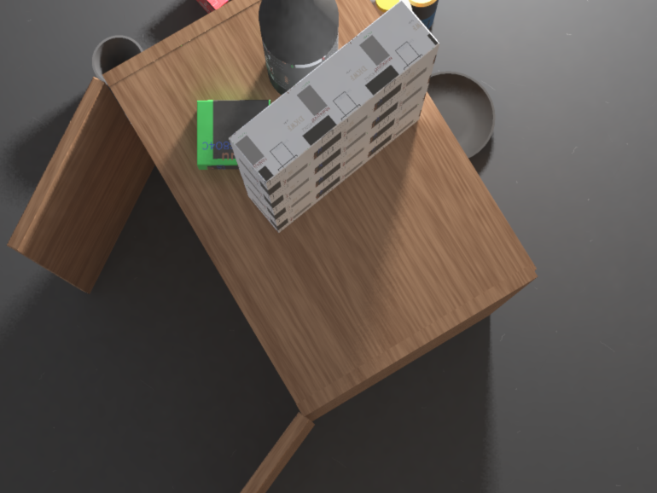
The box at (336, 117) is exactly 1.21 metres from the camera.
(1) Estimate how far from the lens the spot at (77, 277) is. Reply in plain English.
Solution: In camera coordinates, the spot at (77, 277) has a depth of 1.81 metres.
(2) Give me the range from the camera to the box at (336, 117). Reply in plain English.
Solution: The camera sees the box at (336, 117) at a depth of 1.21 metres.
